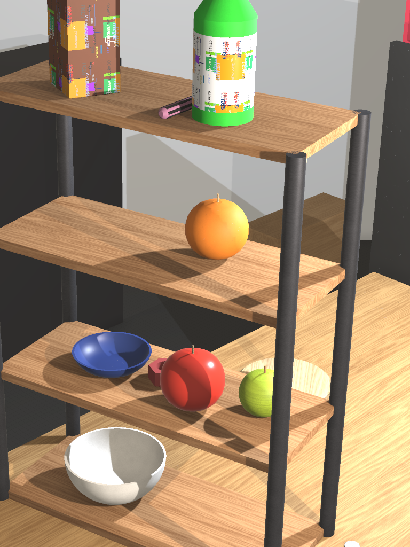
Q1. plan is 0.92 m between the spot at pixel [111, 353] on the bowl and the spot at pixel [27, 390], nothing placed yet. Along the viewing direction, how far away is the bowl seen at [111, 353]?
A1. ~1.59 m

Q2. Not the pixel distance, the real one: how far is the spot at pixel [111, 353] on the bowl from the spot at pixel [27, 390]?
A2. ~1.69 m

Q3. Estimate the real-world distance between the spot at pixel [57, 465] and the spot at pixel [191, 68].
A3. ~2.31 m

